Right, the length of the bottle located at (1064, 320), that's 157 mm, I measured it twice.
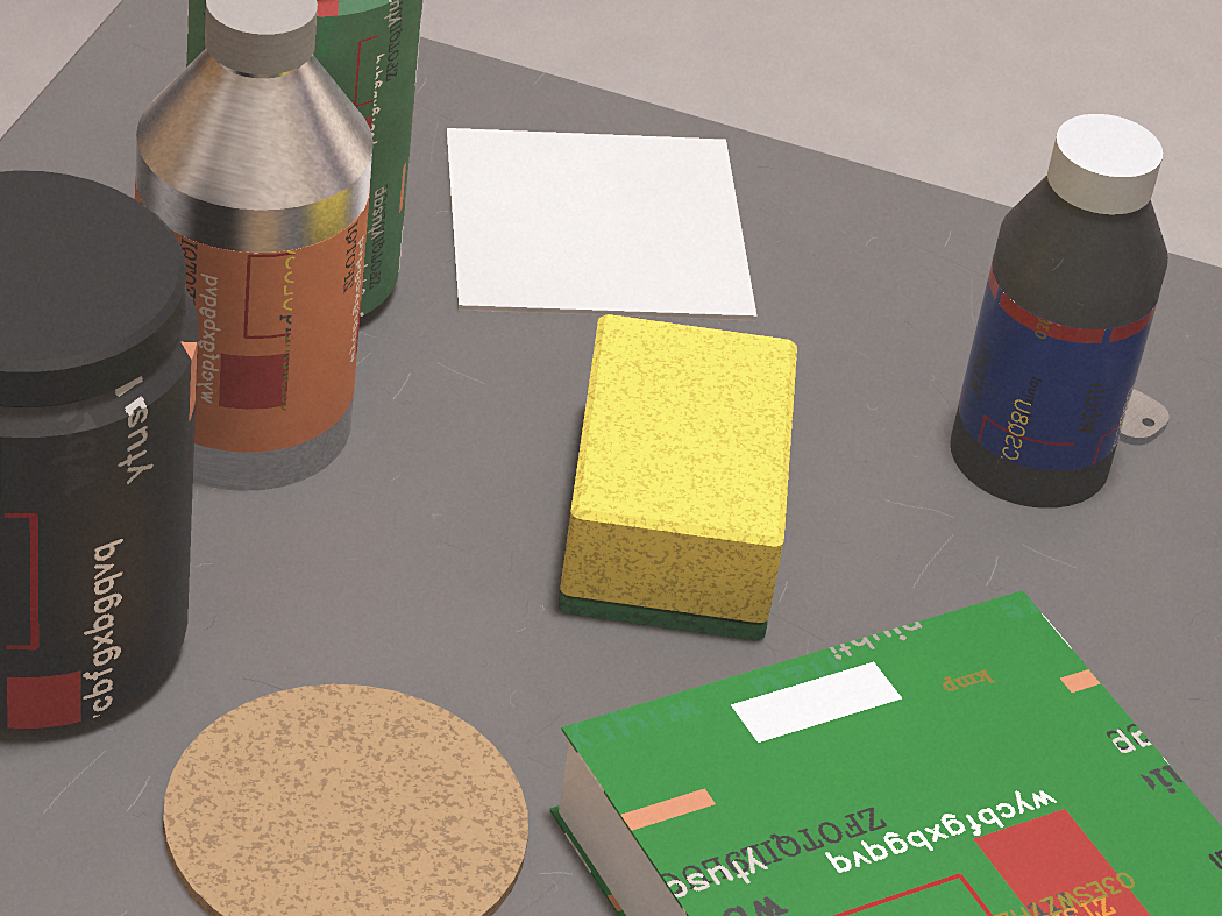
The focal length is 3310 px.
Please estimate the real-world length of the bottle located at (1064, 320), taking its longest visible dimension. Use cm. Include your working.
True size ≈ 15.7 cm (from the question)
No estimate is needed, so the answer is 15.7 cm.
